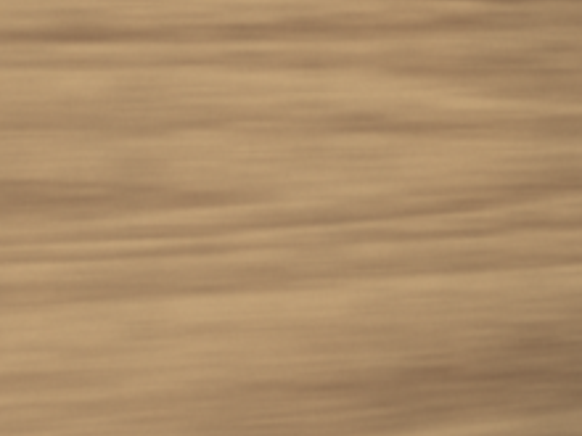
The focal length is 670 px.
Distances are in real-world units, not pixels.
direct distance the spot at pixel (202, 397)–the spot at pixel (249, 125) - 10 cm
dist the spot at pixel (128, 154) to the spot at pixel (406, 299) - 12 cm
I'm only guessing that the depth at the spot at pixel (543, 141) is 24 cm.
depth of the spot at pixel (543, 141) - 26 cm
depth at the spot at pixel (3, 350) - 24 cm
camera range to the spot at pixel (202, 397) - 24 cm
